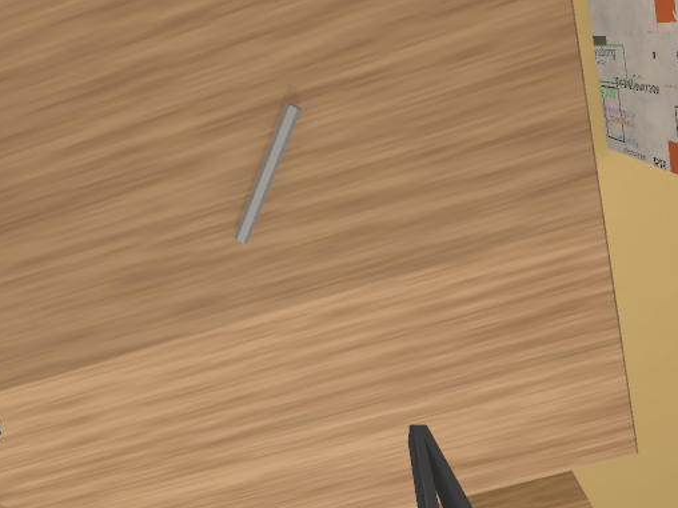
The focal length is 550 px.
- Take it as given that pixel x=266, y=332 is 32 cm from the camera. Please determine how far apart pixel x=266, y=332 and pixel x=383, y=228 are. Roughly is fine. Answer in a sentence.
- It comes to 9 cm.
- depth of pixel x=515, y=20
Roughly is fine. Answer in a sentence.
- The camera is 26 cm from pixel x=515, y=20.
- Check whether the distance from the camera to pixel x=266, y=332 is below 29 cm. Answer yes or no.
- No
